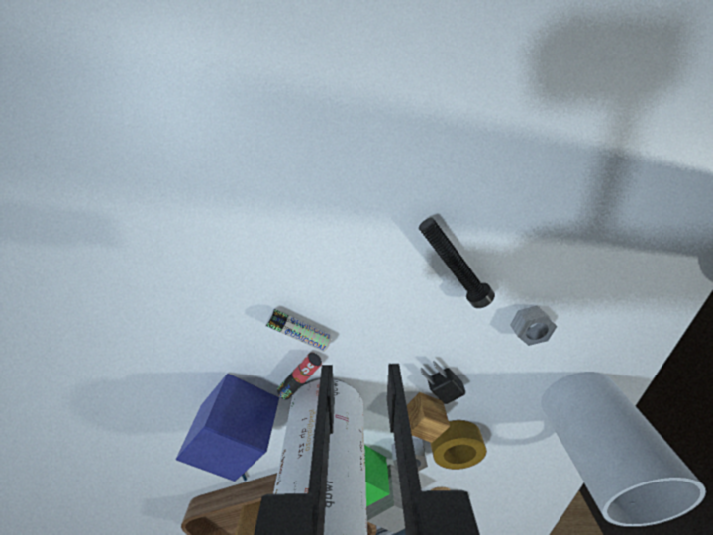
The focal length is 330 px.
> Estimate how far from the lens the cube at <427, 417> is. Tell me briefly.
Roughly 280 millimeters.
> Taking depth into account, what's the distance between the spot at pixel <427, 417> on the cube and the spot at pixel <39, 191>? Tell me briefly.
About 322 millimeters, straight-line.
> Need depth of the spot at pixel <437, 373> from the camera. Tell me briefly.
That's 289 millimeters.
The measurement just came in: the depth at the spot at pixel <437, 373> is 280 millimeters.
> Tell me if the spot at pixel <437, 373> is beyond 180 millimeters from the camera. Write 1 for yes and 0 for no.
1
